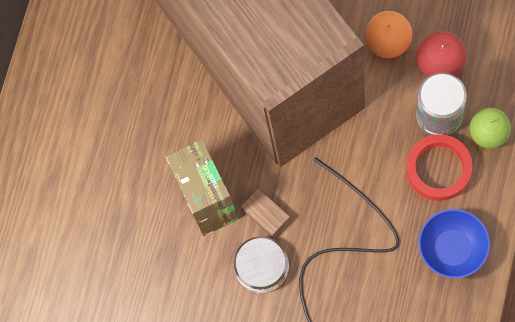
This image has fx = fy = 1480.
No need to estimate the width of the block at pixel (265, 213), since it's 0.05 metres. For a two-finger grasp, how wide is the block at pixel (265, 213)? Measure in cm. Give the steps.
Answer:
True size: about 5.0 cm (given)
There's nothing to calculate: the width is 5.0 cm.
